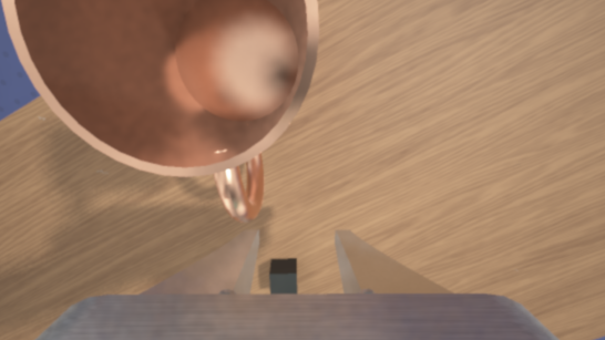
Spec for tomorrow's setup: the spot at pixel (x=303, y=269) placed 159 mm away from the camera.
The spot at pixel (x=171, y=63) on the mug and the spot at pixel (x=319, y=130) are 98 mm apart.
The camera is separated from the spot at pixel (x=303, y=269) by 214 mm.
